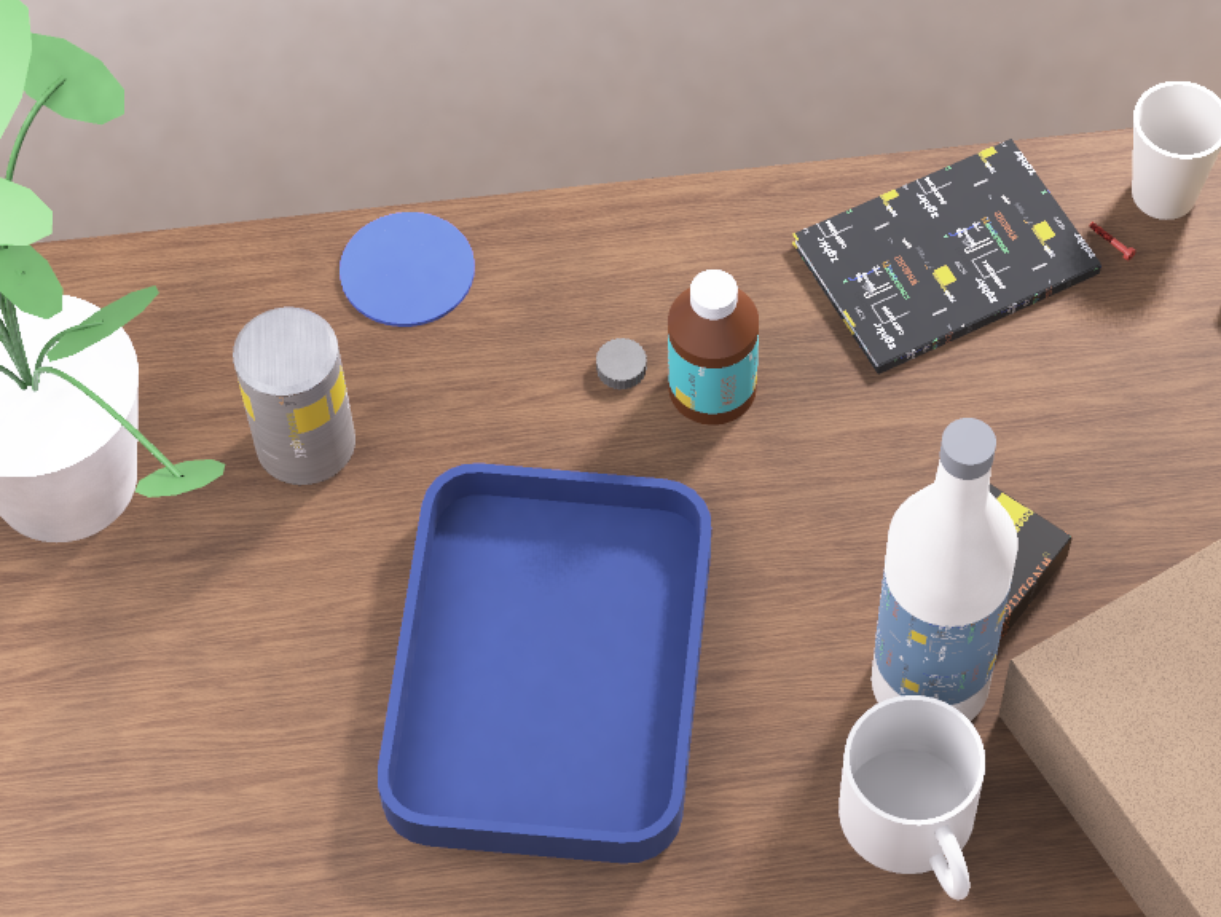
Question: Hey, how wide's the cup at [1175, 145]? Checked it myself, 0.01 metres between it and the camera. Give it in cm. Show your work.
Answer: 0.01 metres can't be right, so I'll go by the picture.
Distance from the camera ≈ 199.4 cm
Opposite edges: (1134, 149), (1219, 152)
Size in the image = √((1219 − 1134)² + (152 − 149)²) = 85 px
Focal length ≈ 2930 px
Physical size = distance from the camera × size in the image ÷ focal length = 199.4 × 85 ÷ 2930 = 5.8 cm
